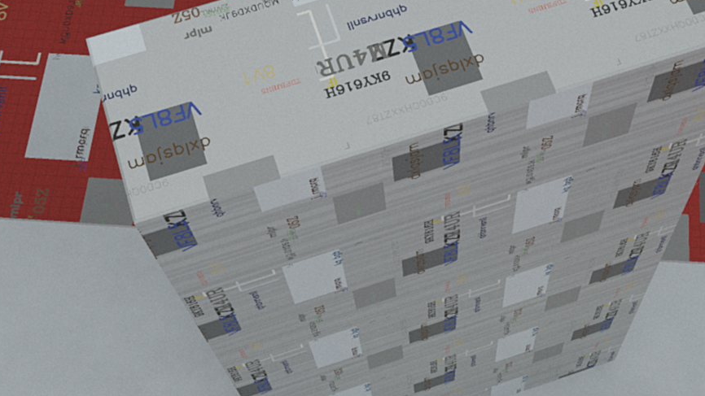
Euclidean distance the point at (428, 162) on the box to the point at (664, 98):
0.073 m
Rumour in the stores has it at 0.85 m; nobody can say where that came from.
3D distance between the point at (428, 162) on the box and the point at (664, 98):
0.073 m
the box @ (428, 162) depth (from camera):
0.33 m
